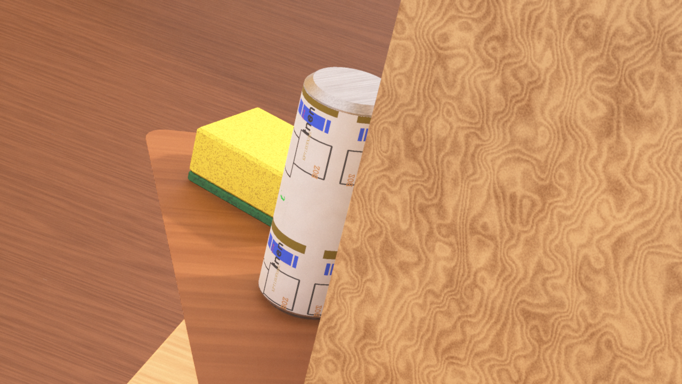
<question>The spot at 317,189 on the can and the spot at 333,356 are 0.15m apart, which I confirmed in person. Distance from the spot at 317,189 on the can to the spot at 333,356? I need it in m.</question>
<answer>0.15m</answer>
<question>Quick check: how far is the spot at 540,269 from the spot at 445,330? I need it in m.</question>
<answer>about 0.08m</answer>
